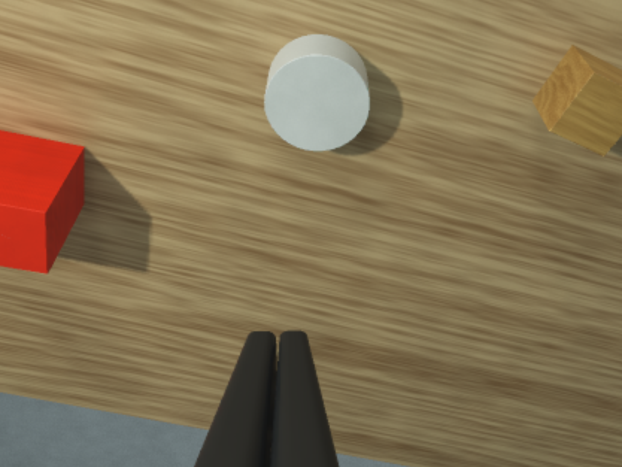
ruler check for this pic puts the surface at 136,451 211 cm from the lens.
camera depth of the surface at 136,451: 211 cm.
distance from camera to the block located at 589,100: 34 cm.
